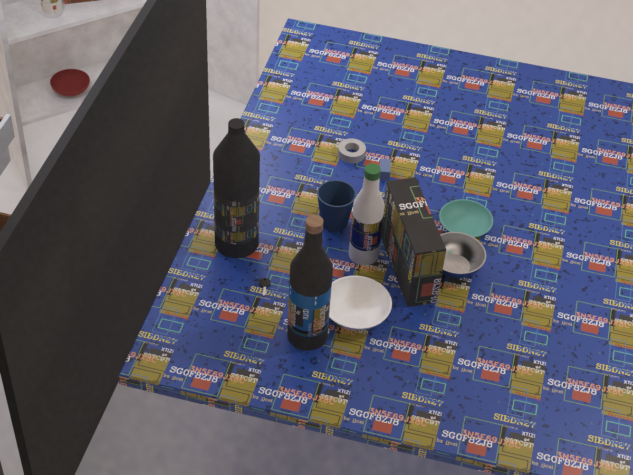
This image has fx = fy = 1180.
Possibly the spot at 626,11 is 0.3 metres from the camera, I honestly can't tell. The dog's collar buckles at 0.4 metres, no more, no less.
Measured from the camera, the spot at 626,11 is 4.1 metres away.
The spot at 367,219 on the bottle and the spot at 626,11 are 2.3 metres apart.
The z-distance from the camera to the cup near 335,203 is 2.4 metres.
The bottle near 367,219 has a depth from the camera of 2.3 metres.
